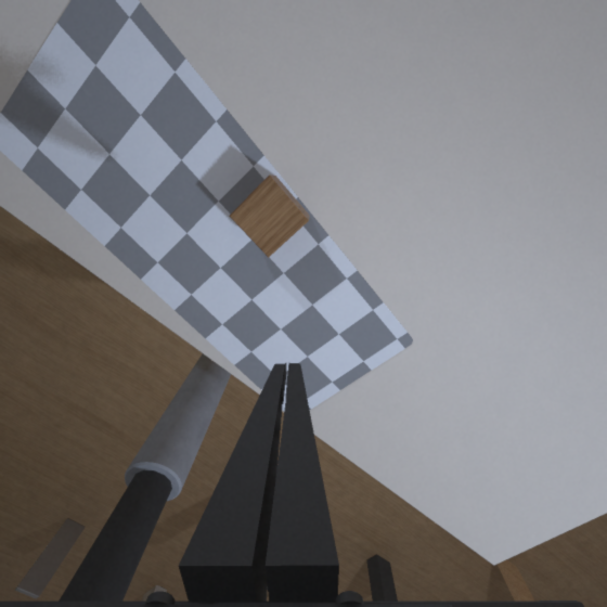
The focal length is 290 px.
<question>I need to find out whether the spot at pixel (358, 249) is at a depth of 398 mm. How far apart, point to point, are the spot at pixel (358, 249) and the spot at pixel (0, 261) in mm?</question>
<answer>1643 mm</answer>
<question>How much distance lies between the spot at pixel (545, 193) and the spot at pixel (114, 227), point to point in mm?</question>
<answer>463 mm</answer>
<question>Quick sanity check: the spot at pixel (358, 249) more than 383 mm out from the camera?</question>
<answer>Nope</answer>
